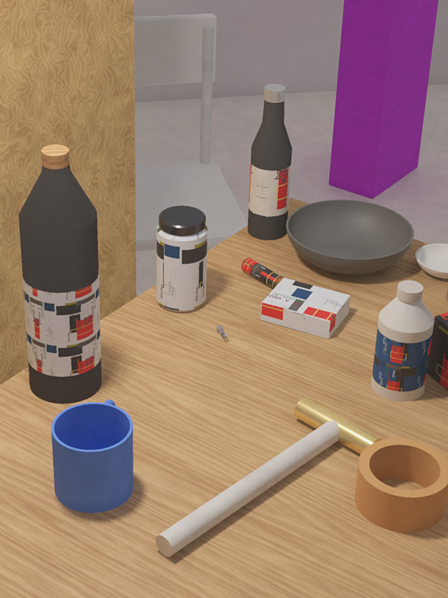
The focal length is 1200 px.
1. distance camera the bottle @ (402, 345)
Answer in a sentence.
The bottle @ (402, 345) has a depth from the camera of 5 ft.
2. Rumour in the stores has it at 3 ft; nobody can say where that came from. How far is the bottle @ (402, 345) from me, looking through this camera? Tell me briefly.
The scene depth at the bottle @ (402, 345) is 5 ft.
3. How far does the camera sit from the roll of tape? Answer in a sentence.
The z-distance from the camera to the roll of tape is 4 ft.
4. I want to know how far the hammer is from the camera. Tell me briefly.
Measured from the camera, the hammer is 4 ft away.
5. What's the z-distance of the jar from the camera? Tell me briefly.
The depth of the jar is 5 ft.
